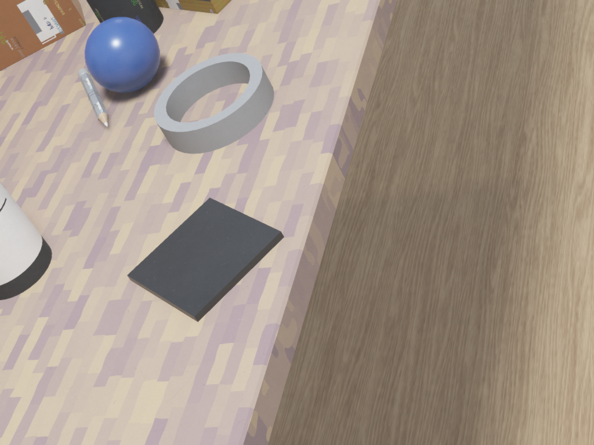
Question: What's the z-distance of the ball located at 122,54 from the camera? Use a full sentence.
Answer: The depth of the ball located at 122,54 is 981 mm.

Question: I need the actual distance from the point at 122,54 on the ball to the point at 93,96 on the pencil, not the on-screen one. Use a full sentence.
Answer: The straight-line distance between the point at 122,54 on the ball and the point at 93,96 on the pencil is 67 mm.

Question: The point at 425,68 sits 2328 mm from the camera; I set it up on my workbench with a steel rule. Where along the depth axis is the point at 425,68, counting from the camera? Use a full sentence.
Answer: Relative to the camera, the point at 425,68 sits at a depth of 2328 mm.

